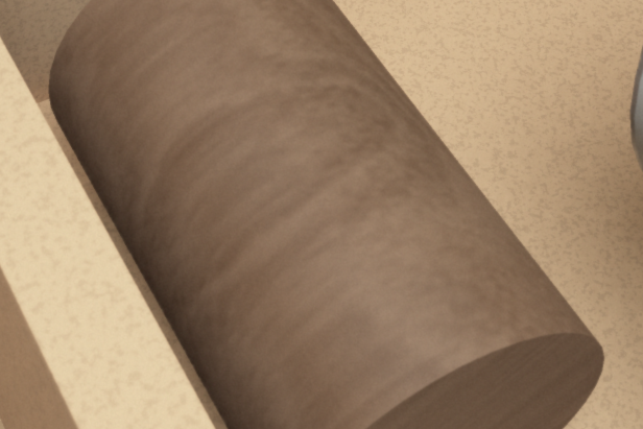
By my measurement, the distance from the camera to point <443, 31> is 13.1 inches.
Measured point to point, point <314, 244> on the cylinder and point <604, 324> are 3.5 inches apart.
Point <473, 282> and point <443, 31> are 5 inches apart.
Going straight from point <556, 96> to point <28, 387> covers 6.5 inches.
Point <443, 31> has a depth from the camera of 13.1 inches.
